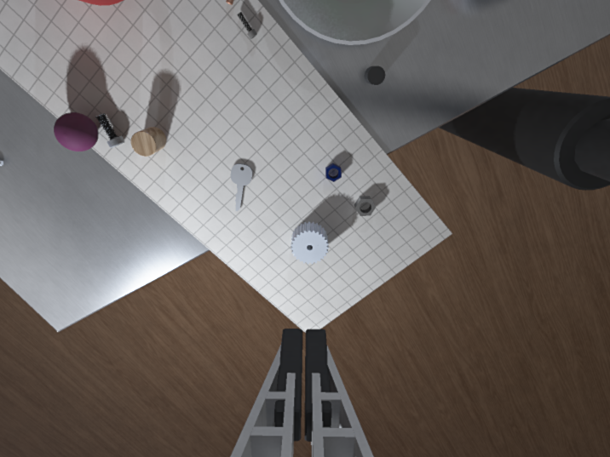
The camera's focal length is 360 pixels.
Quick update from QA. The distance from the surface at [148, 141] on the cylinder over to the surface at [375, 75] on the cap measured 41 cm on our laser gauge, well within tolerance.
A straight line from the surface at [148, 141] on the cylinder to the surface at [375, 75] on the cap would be 41 cm long.
